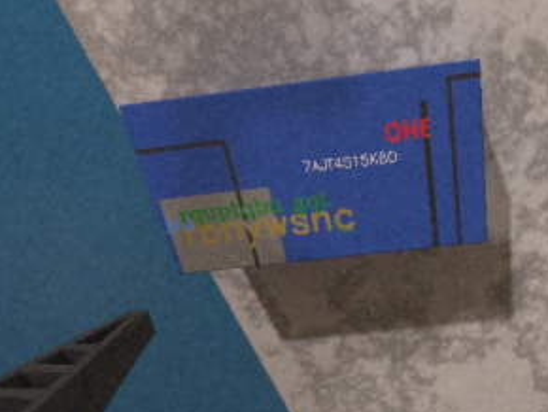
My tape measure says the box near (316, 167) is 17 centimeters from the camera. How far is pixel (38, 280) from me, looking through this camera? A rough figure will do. ~111 centimeters.
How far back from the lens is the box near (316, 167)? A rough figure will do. 17 centimeters.
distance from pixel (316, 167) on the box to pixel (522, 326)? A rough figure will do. ~14 centimeters.
